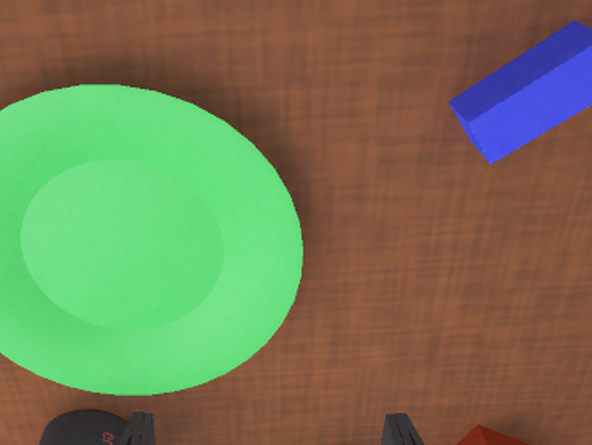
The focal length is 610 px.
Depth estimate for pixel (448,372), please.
39.1 centimetres.

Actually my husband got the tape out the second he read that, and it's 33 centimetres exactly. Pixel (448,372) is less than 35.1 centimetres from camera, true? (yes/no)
Yes.

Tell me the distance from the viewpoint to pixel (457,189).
27.4 centimetres.

